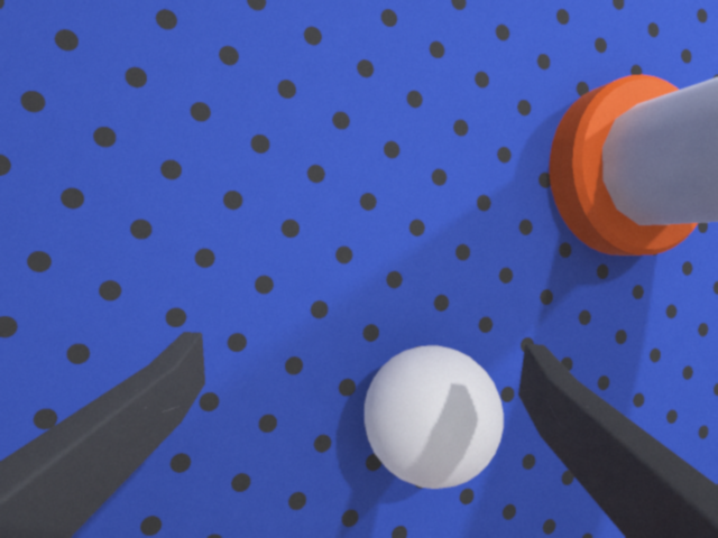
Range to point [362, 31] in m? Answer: 0.23 m
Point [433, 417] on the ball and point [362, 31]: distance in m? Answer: 0.167 m
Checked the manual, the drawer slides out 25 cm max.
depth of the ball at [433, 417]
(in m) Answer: 0.186 m
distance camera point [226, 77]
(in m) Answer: 0.213 m
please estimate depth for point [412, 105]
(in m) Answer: 0.238 m
